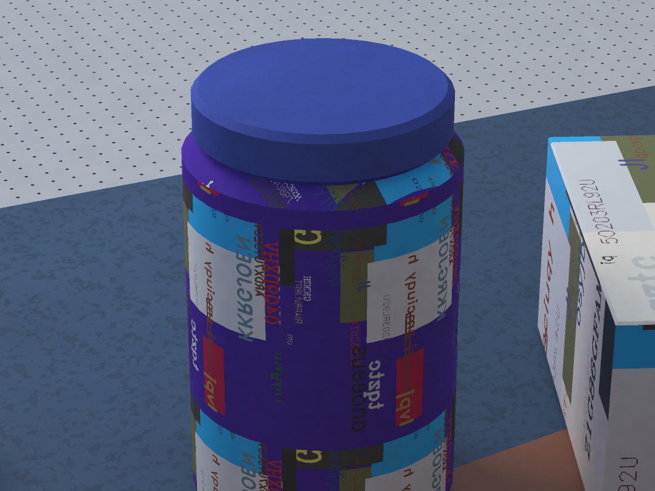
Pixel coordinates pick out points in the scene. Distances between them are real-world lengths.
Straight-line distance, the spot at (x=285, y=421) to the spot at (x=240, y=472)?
26 millimetres

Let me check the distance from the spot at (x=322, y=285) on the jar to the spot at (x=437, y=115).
55 millimetres

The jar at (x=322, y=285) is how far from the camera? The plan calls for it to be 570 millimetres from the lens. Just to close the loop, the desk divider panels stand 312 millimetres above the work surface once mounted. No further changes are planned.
534 millimetres

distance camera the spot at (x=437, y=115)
534 millimetres

